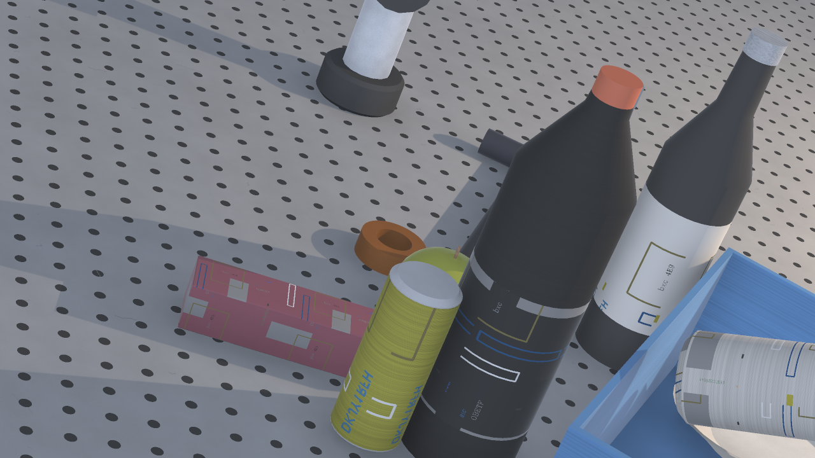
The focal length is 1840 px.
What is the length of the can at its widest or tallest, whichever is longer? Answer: 0.14 meters
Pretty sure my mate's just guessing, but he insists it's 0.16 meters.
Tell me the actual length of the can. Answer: 0.14 meters
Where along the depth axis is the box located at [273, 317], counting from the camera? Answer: 1.34 meters
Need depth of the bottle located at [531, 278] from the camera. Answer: 1.23 meters
